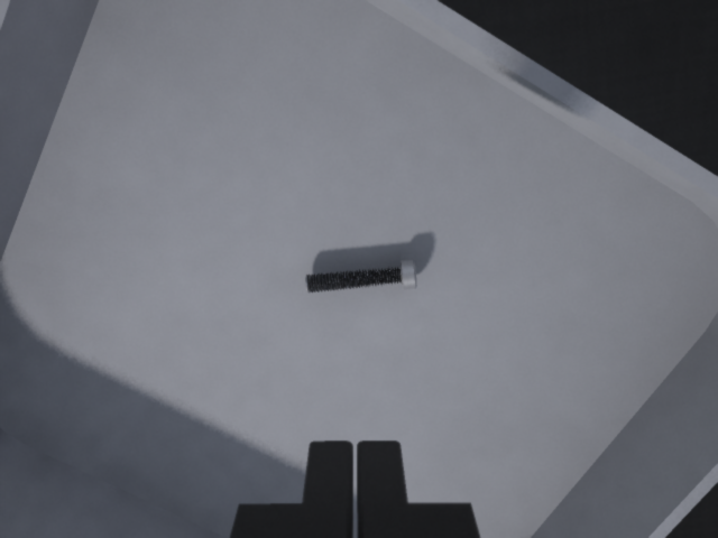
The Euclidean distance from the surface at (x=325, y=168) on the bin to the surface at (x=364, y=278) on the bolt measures 46mm.
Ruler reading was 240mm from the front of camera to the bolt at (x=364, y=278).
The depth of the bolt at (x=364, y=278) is 240mm.
